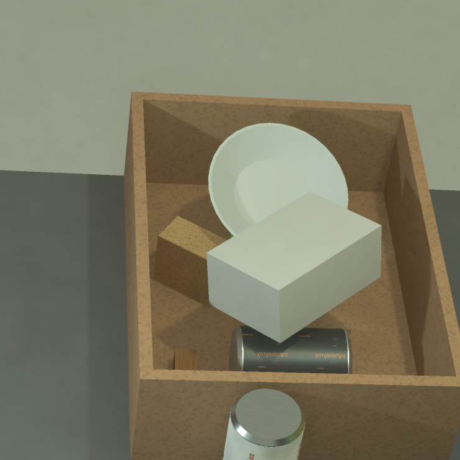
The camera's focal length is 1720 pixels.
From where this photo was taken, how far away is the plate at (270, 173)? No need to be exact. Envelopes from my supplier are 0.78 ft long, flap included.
about 6 ft
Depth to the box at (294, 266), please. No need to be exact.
about 5 ft
